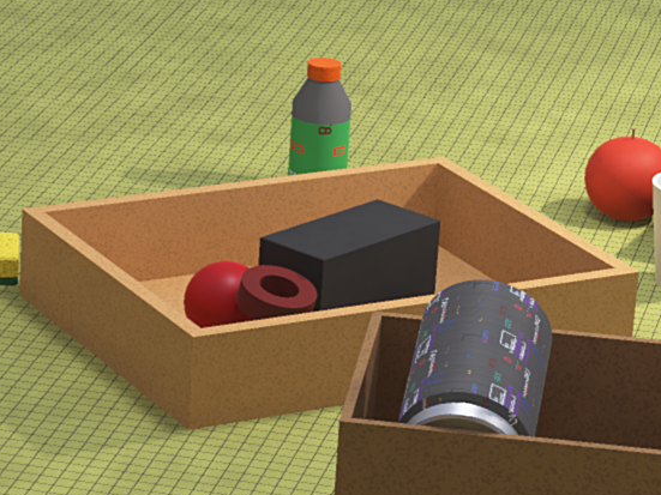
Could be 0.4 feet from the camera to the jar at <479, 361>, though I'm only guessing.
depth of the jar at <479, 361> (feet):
7.4
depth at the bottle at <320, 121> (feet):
10.2
